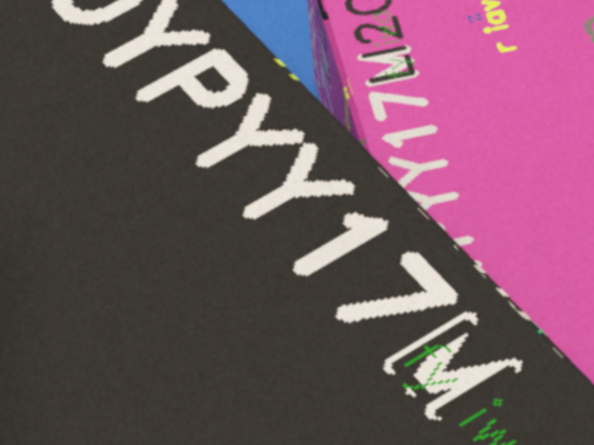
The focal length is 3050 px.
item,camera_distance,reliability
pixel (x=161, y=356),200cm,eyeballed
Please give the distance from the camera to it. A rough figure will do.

33cm

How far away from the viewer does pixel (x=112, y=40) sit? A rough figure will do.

36cm

